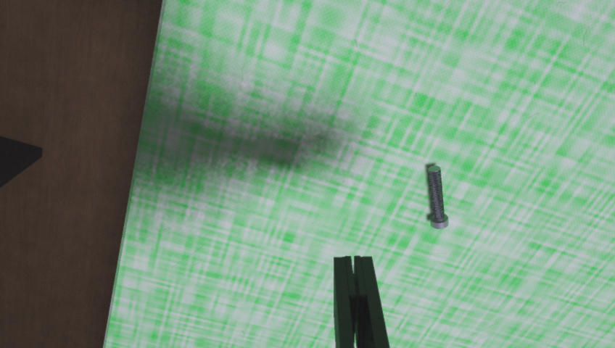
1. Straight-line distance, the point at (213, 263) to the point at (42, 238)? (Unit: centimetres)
Roughly 136.9 cm
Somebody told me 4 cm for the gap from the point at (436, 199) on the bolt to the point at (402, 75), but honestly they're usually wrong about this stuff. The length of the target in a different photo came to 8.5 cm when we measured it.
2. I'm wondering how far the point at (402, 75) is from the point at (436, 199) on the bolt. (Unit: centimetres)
Roughly 6.6 cm
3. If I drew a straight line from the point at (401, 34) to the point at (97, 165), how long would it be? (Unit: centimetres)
Roughly 122.5 cm
